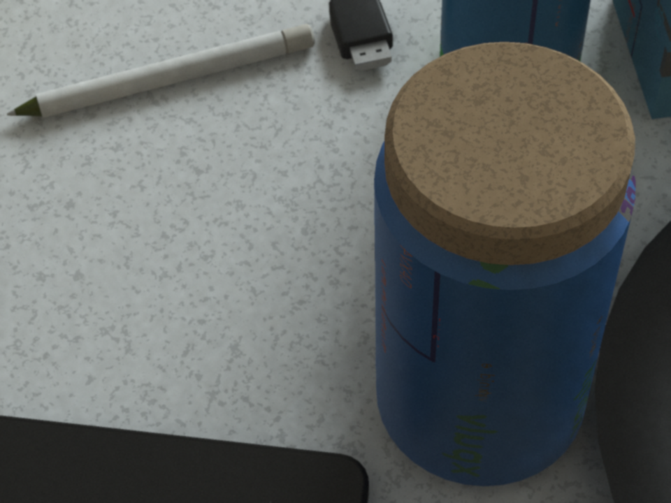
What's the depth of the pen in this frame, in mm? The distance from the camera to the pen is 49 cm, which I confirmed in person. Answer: 490 millimeters
